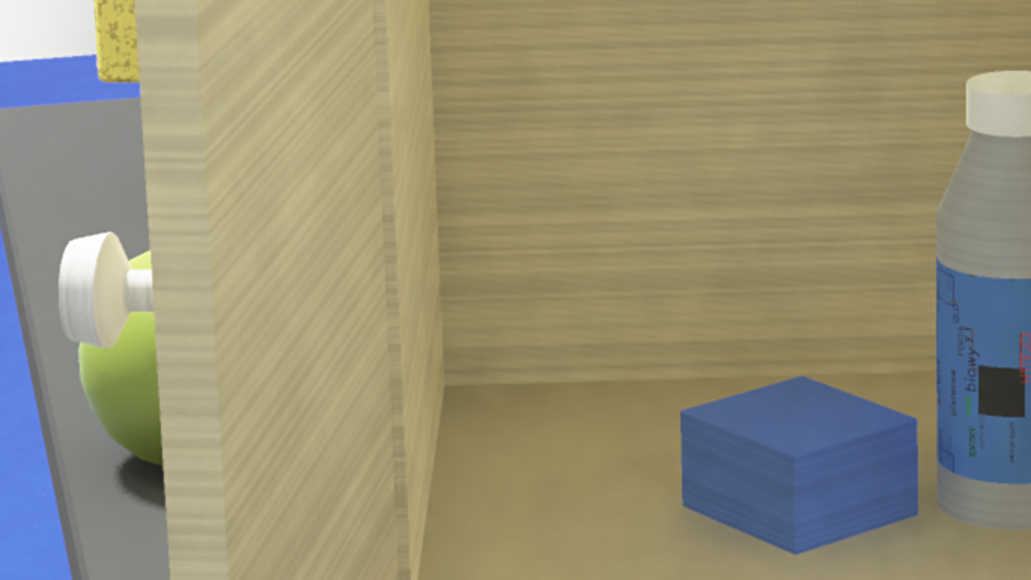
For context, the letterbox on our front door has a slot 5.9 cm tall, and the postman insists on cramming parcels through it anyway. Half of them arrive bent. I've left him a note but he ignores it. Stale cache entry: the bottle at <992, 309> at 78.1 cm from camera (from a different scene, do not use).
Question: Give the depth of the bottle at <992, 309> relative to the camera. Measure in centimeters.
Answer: about 106.5 cm

